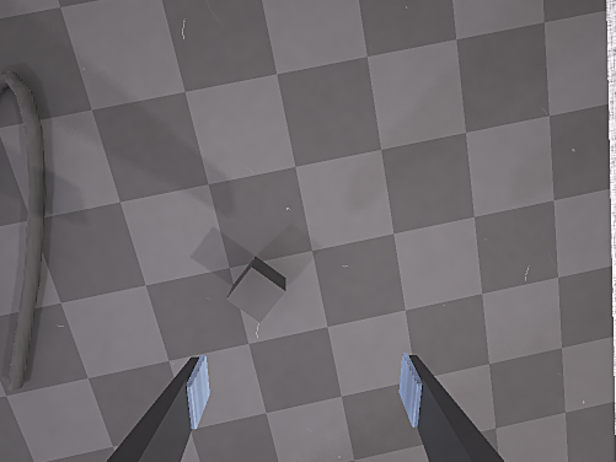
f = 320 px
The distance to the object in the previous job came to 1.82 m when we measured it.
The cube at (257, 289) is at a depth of 0.164 m.
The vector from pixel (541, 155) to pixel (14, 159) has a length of 0.286 m.
